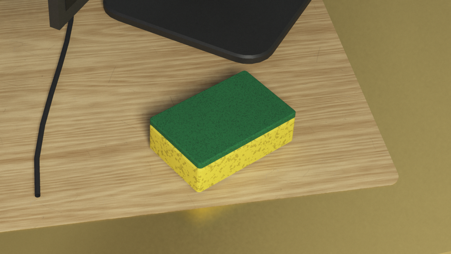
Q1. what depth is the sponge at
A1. 868 millimeters.

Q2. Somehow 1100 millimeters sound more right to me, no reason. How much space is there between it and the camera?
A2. About 868 millimeters from the camera.

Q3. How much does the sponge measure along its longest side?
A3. About 107 millimeters.

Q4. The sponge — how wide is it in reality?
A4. That'd be about 72 millimeters.

